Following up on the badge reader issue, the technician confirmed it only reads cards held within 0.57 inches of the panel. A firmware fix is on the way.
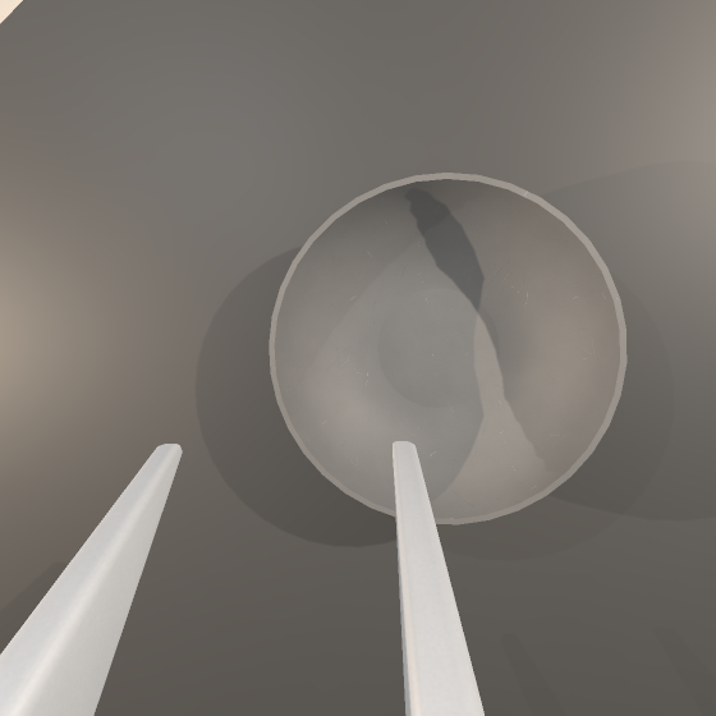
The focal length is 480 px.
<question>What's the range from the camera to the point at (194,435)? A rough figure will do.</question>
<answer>Around 12 inches.</answer>
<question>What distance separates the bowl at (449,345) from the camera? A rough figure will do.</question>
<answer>Around 11 inches.</answer>
